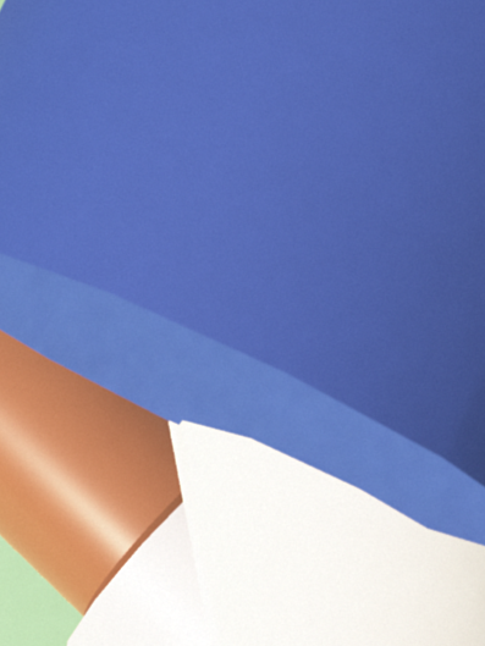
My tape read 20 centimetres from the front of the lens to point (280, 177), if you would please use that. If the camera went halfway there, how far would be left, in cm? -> 10 centimetres.
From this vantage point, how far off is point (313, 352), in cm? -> ~20 centimetres.
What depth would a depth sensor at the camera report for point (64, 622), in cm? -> ~51 centimetres.
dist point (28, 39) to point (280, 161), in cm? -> ~4 centimetres.
